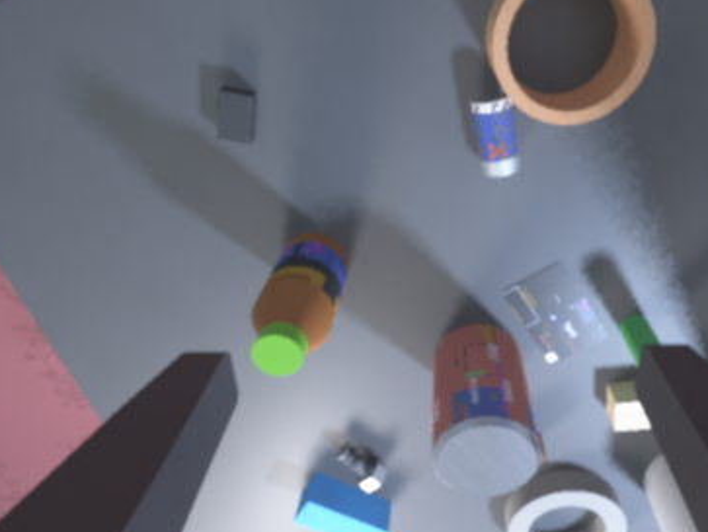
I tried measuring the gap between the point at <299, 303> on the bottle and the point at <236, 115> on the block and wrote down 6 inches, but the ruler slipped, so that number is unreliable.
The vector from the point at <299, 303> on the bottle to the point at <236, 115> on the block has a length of 5.1 inches.
